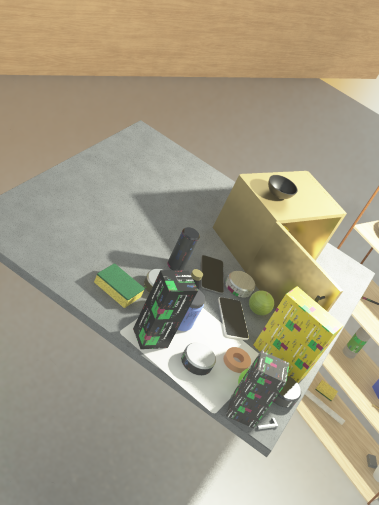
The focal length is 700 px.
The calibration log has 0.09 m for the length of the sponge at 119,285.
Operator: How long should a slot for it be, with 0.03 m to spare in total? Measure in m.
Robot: 0.12
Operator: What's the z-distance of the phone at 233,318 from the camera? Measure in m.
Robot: 1.47
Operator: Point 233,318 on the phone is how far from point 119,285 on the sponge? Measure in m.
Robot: 0.26
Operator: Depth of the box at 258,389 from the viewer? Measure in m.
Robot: 1.21
